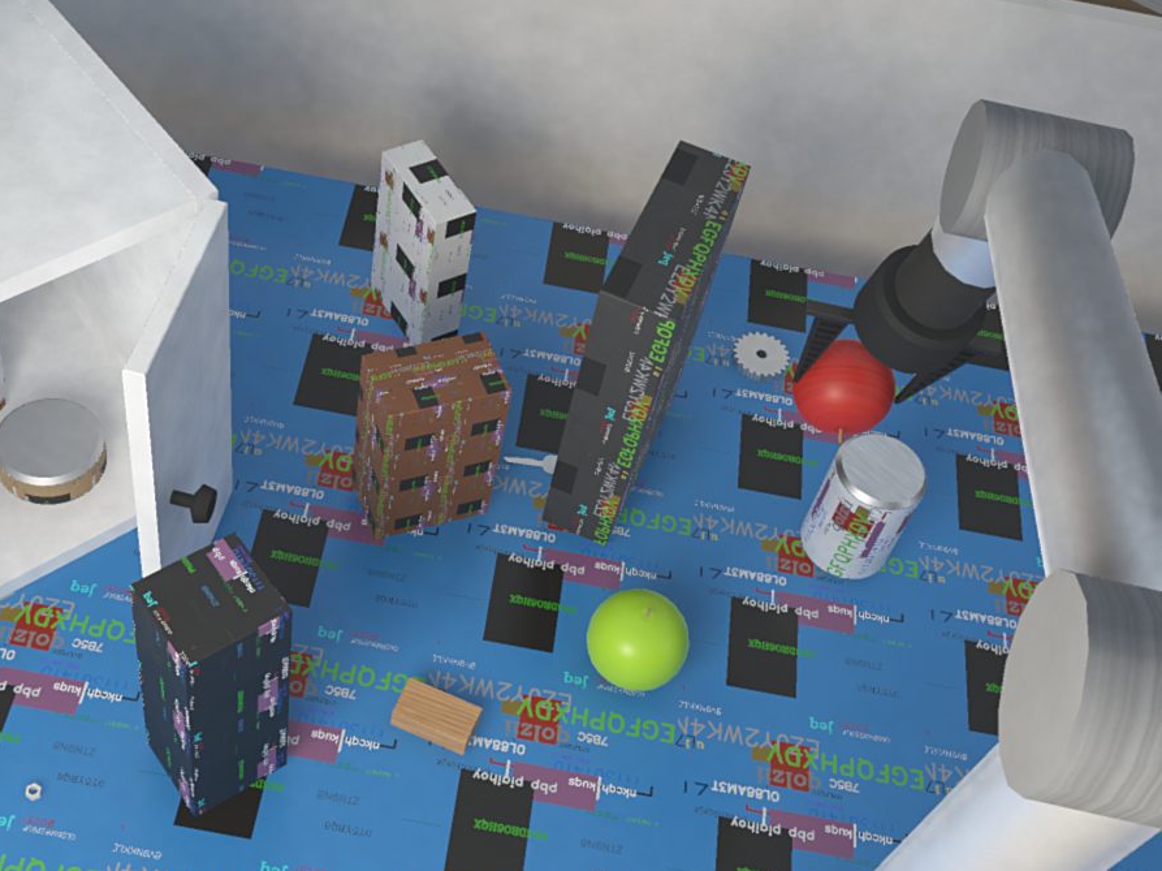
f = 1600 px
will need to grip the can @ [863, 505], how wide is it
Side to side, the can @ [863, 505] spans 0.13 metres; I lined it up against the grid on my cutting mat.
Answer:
0.13 metres wide.
